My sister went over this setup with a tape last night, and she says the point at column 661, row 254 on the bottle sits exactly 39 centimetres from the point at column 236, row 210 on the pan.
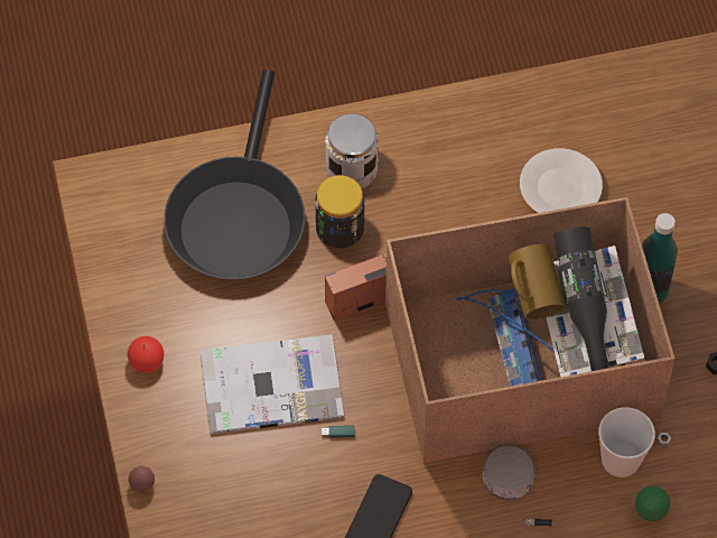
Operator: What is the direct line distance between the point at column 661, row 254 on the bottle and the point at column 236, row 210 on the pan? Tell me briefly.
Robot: Using the given value, 39 centimetres.
